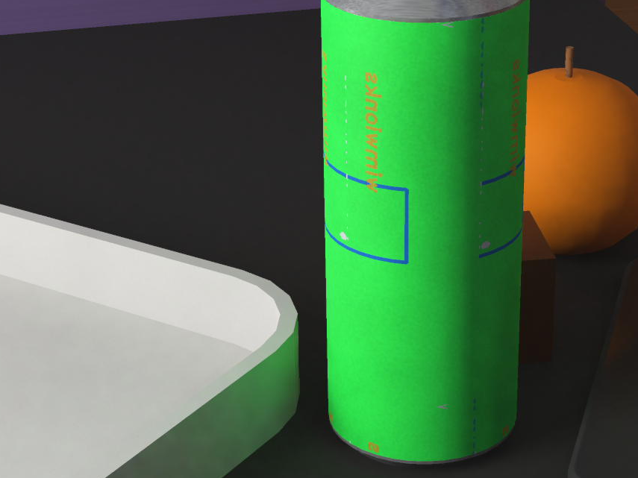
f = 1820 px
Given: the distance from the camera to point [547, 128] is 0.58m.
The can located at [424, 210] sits 0.46m from the camera.
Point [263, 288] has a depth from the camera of 0.54m.
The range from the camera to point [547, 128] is 0.58m.
